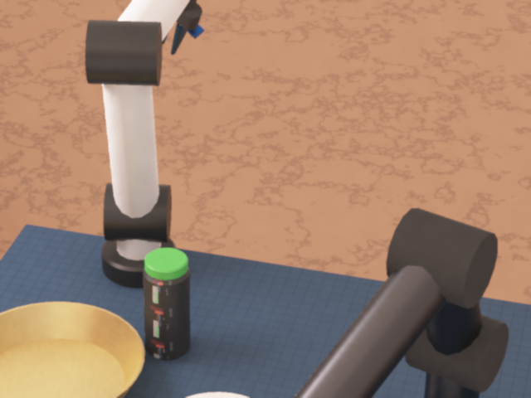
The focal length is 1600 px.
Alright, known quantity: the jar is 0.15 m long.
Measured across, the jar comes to 0.06 m.
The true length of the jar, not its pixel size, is 0.15 m.
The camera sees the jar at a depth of 2.03 m.
